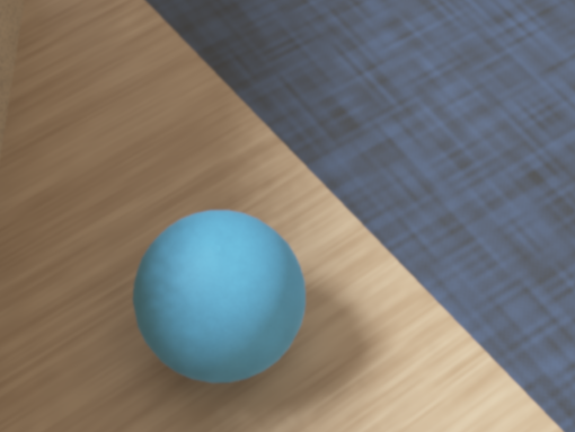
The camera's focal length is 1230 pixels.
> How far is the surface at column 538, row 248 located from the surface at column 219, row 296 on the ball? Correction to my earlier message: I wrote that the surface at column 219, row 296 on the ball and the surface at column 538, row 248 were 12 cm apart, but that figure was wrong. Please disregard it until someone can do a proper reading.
That's roughly 13.6 cm.
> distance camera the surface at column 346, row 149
Maybe 47.9 cm.
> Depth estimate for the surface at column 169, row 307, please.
It's 38.1 cm away.
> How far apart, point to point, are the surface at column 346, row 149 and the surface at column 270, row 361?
11.4 cm
